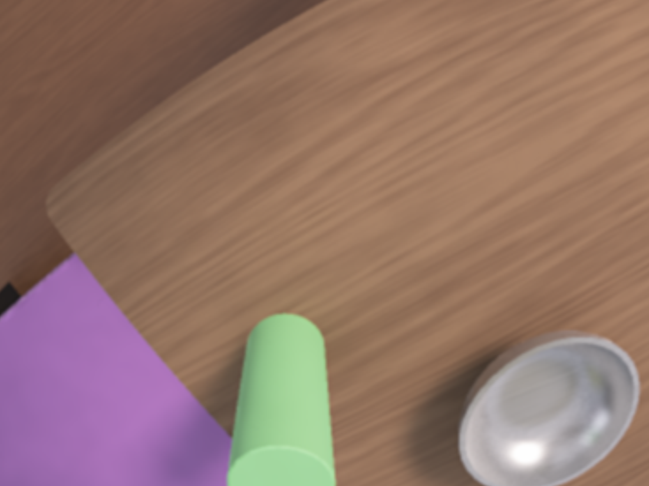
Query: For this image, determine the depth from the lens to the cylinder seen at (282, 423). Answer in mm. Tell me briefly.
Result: Approximately 162 mm.
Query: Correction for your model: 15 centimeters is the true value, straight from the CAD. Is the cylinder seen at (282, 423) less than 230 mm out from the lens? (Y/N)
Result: Y.
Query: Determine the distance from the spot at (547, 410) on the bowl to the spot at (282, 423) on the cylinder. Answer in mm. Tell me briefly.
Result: Straight line: 153 mm.
